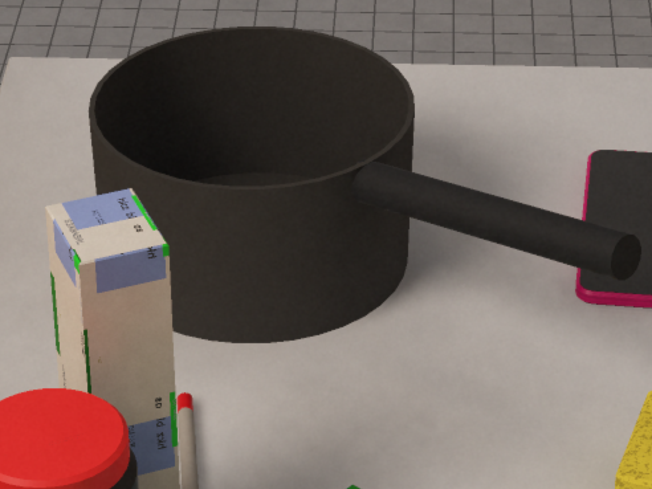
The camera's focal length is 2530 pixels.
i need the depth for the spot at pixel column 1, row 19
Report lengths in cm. 354.8 centimetres
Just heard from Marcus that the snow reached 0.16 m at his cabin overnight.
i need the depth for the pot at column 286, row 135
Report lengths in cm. 142.1 centimetres
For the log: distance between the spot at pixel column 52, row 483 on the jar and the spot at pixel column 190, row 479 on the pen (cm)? 20.6 centimetres
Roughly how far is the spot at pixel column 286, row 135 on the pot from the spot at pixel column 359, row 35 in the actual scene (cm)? 209.7 centimetres
